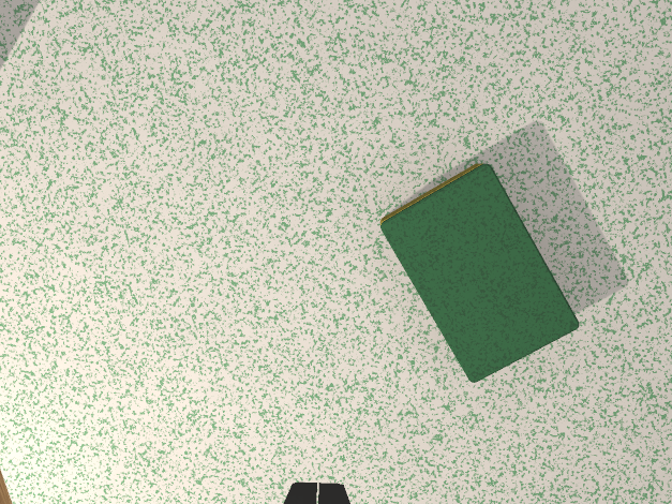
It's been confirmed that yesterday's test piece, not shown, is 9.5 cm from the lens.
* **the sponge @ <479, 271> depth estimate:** 29.2 cm
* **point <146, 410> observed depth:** 34.3 cm
